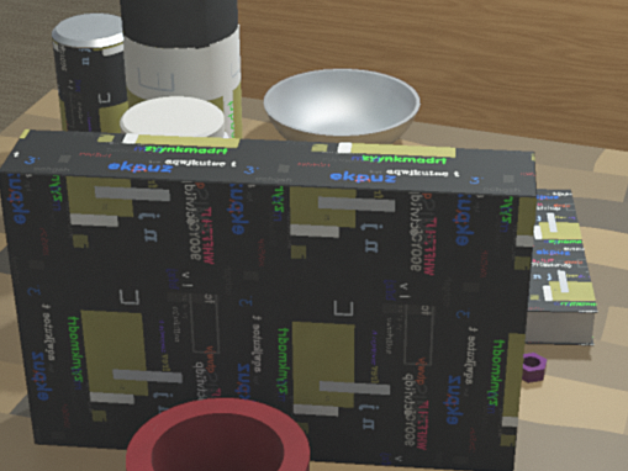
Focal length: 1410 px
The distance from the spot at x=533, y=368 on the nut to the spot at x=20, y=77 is 105.4 inches.
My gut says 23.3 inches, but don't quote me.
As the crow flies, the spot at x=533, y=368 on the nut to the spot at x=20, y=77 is 105.4 inches.
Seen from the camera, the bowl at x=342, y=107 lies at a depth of 50.5 inches.
